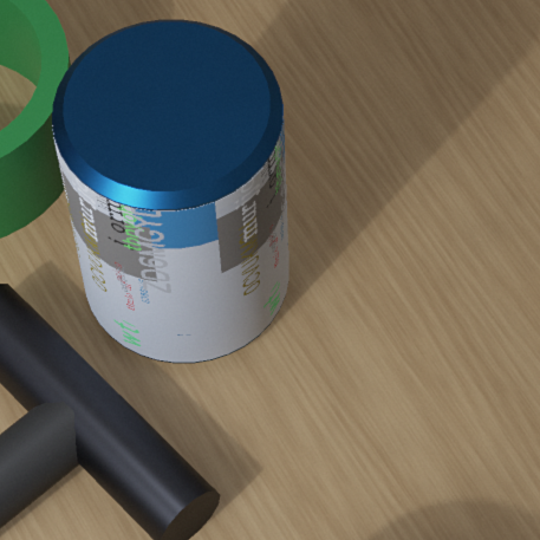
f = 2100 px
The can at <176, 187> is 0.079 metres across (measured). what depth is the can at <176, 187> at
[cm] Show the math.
Real span = 7.9 cm (from the question)
Endpoints: (70, 212), (285, 169)
Span in the image = √((285 - 70)² + (212 - 169)²) = 219 px
Distance = focal length · real span / span in the image = 2100 · 7.9 / 219 = 75.8 cm
